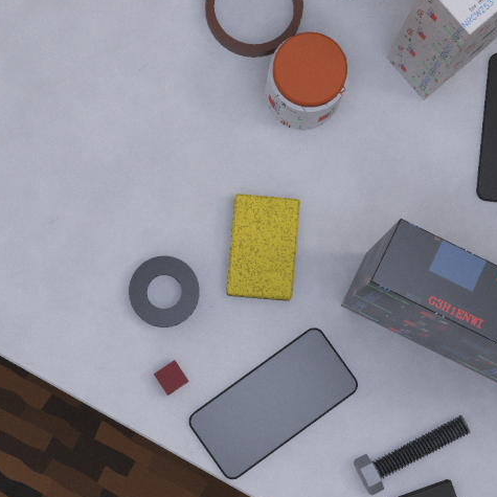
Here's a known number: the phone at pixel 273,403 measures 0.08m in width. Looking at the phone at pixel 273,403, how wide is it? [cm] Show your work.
Actual span = 8.0 cm (given)
No estimate is needed, so the answer is 8.0 cm.
